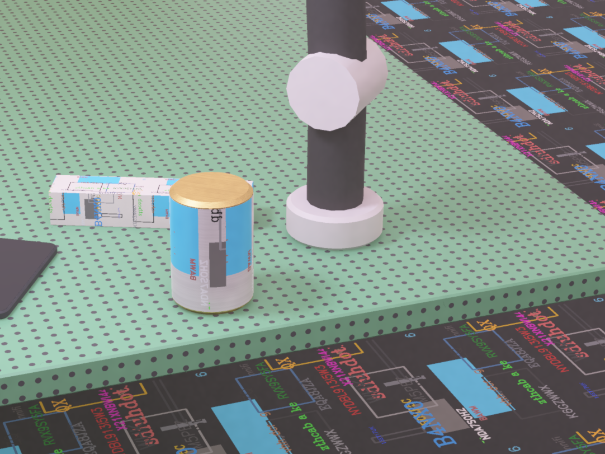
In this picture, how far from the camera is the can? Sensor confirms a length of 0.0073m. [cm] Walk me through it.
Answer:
0.0073m can't be right, so I'll go by the picture.
Real span ~ 12.7 cm
Edge pixels: (211, 172), (211, 314)
Apparent span = 314 - 172 = 142 px
Focal length ~ 1560 px
Distance = focal length * real span / apparent span = 1560 * 12.7 / 142 = 139.5 cm
